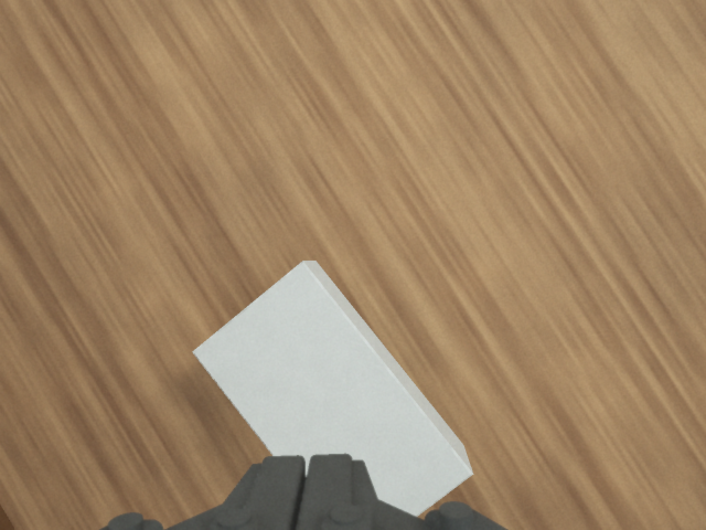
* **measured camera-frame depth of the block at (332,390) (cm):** 16.5
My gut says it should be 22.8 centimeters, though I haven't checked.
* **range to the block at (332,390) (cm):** 16.5
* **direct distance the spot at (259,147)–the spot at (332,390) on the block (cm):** 9.3
